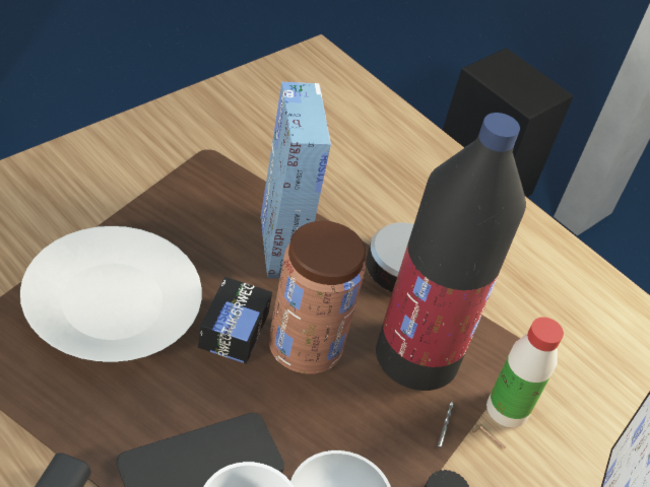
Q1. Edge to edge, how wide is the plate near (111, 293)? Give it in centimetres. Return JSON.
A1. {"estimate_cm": 17.6}

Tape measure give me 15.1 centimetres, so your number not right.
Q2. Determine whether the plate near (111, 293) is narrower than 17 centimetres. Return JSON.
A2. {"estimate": true}

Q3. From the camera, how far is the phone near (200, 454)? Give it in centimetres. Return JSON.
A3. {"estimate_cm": 79.1}

